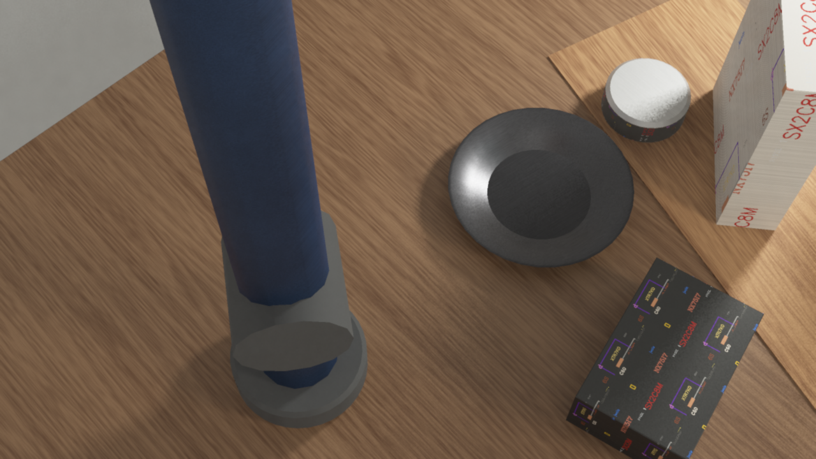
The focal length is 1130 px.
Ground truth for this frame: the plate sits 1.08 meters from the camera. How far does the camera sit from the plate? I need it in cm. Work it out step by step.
Distance from the camera = 108.0 cm (your figure)
There's nothing to calculate: the depth is 108.0 cm.
